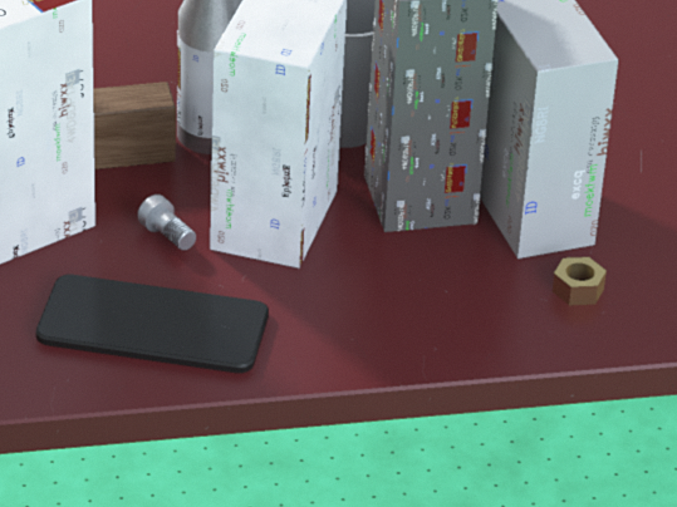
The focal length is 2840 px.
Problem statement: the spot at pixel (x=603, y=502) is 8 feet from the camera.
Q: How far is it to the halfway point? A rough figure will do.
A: 4 feet
